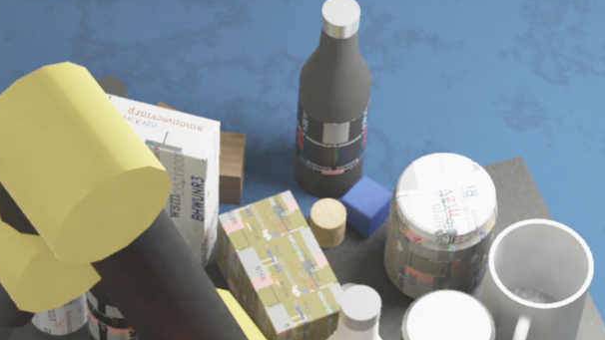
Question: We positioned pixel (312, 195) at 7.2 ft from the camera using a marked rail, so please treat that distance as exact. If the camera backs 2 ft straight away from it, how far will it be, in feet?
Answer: 9.2

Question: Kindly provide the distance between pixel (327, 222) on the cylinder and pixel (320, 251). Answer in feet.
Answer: 0.2

